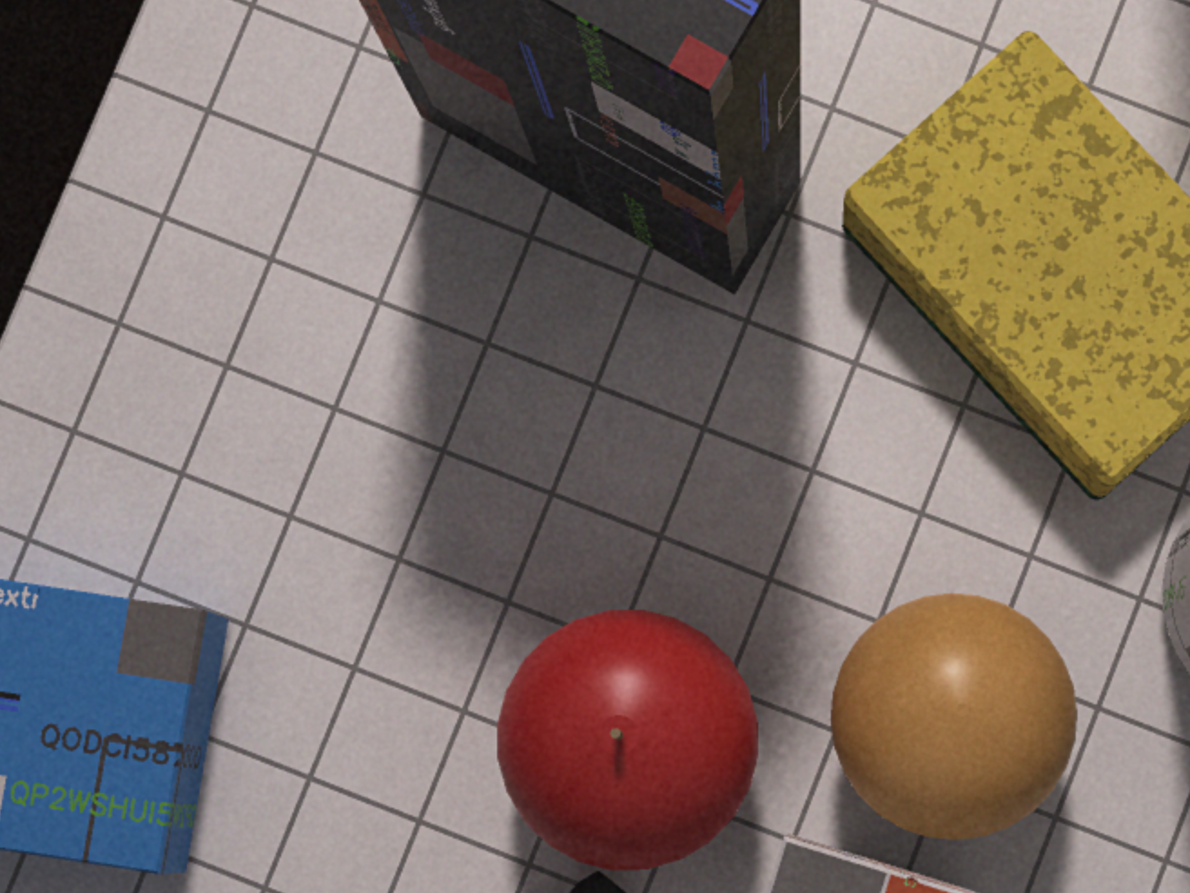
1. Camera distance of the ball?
560 mm
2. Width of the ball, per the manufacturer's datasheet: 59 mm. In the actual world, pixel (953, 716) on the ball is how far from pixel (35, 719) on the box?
231 mm
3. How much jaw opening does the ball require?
59 mm
